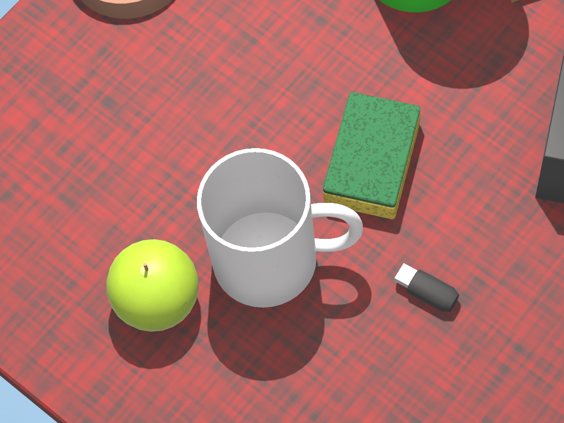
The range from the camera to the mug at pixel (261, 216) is 1.23 meters.
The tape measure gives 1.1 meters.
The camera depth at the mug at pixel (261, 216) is 1.1 meters.
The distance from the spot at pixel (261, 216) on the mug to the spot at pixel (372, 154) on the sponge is 0.09 meters.
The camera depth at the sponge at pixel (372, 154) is 1.09 meters.
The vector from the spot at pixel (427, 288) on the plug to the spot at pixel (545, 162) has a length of 0.12 meters.
